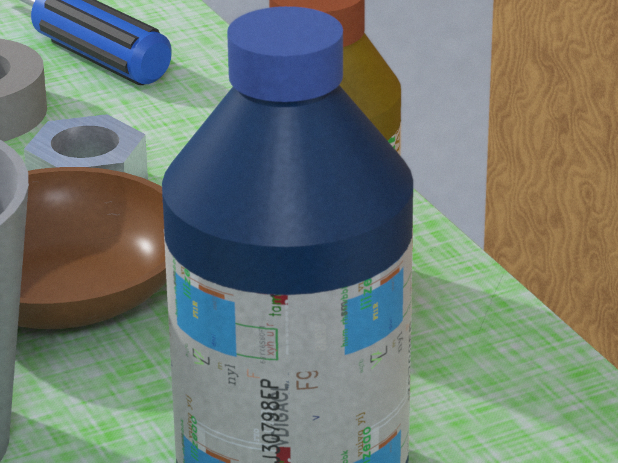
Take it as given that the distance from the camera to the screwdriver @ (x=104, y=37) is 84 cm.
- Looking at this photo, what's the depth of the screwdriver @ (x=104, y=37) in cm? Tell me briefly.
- 84 cm.
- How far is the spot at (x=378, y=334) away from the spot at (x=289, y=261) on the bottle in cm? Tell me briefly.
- Straight line: 3.9 cm.
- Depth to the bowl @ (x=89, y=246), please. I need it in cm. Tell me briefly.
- 72.6 cm from the camera.
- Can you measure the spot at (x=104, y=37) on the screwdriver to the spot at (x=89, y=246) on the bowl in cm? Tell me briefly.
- Straight line: 14.1 cm.
